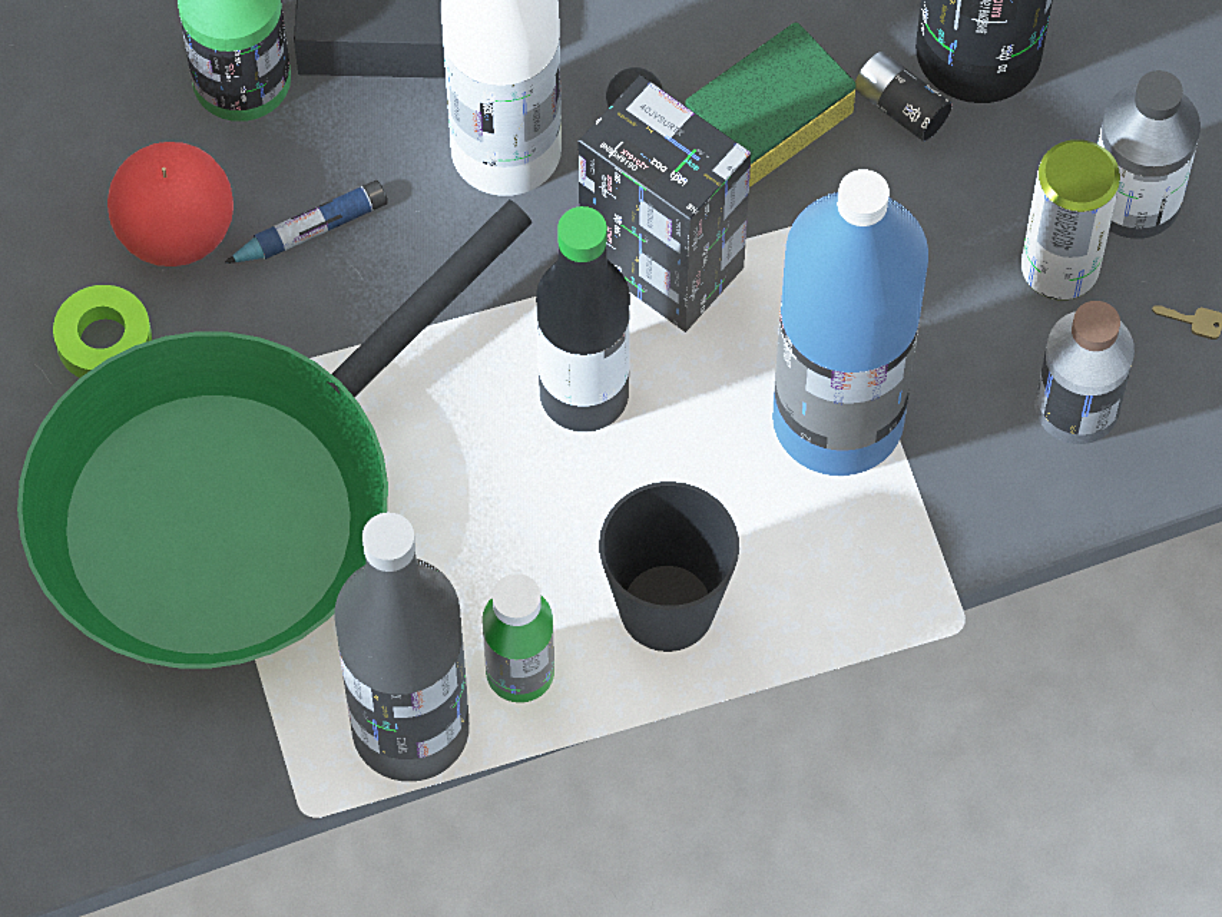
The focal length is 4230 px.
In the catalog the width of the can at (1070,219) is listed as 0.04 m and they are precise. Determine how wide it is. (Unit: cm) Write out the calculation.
Physical size = 4.0 cm (given)
There's nothing to calculate: the width is 4.0 cm.
